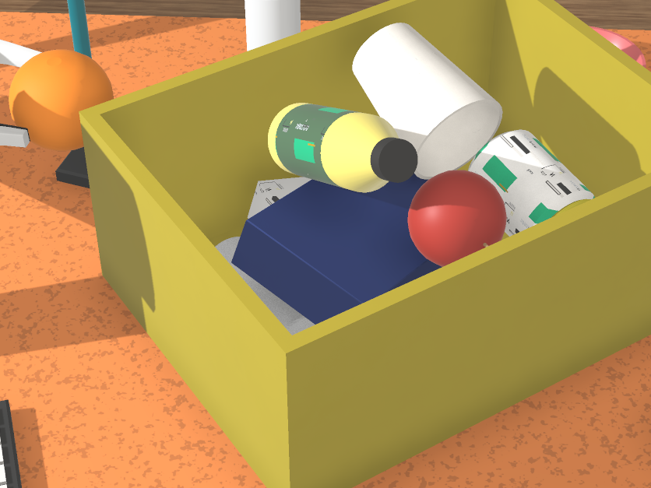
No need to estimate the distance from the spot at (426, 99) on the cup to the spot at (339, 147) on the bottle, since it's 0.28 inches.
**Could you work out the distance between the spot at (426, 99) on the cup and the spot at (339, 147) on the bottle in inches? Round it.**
I think there's been a mix-up: it looks like 5 inches, not 0.28 inches.

